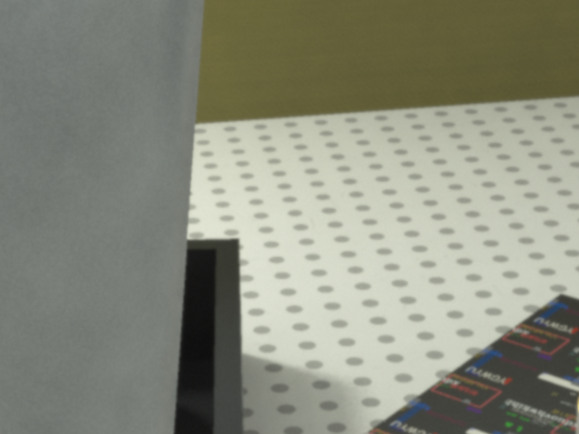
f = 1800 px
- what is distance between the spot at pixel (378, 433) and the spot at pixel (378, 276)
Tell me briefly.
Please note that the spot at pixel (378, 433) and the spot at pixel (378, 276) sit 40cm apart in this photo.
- Between the spot at pixel (378, 433) and the spot at pixel (378, 276), the distance is 40cm.
